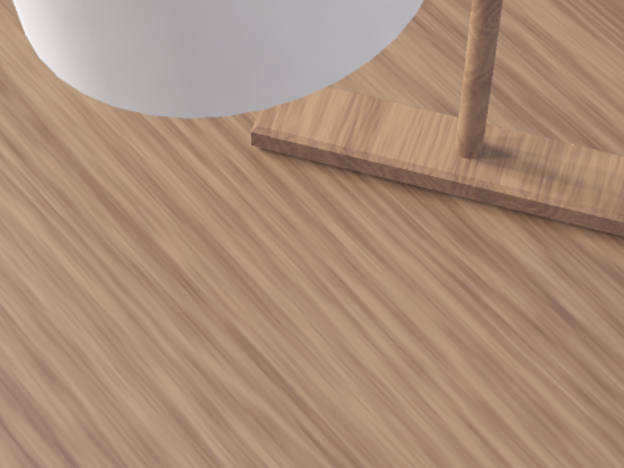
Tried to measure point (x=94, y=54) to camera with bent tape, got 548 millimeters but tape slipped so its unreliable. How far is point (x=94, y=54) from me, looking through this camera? approximately 314 millimeters
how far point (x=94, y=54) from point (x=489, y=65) approximately 314 millimeters
